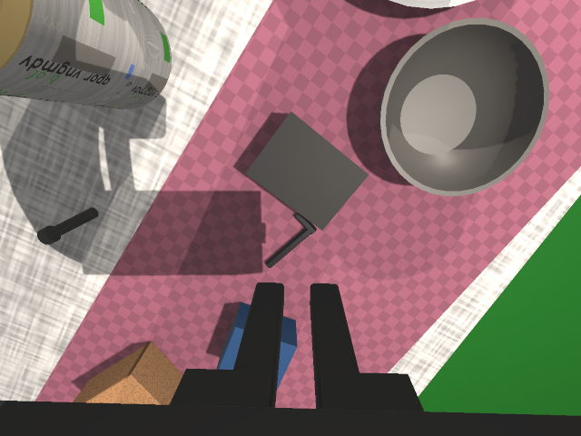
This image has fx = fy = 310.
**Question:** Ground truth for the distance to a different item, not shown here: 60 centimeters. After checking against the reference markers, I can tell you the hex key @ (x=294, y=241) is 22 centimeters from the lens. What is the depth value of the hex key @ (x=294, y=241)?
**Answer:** 22 centimeters.

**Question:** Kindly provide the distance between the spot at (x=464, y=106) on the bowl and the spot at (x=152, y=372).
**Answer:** Approx. 28.3 centimeters.

